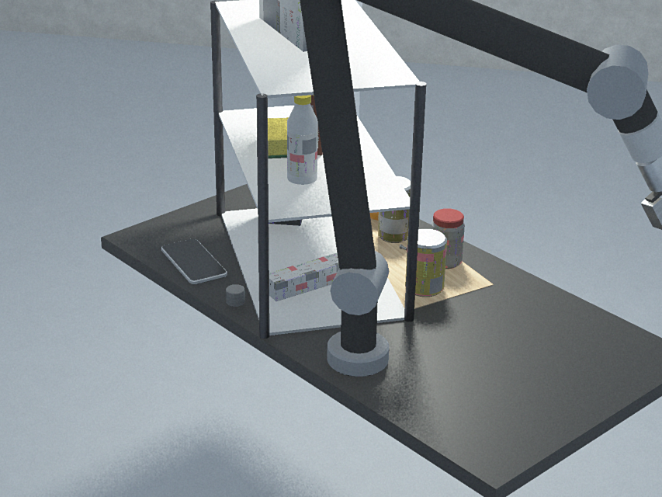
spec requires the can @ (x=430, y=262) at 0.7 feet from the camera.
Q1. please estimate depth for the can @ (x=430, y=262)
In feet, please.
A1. 8 feet

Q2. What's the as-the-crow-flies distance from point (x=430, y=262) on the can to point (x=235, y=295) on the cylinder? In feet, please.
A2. 1.2 feet

